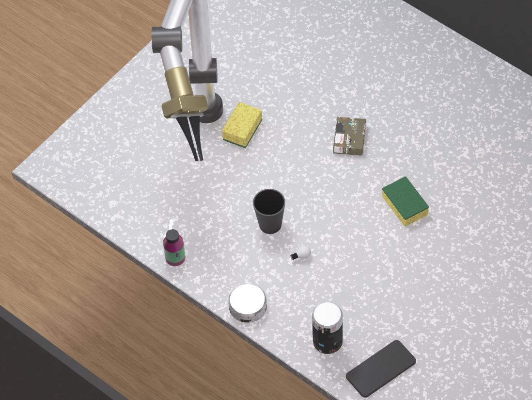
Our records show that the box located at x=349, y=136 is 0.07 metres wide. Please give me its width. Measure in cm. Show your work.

Actual span = 7.0 cm (given)
There's nothing to calculate: the width is 7.0 cm.
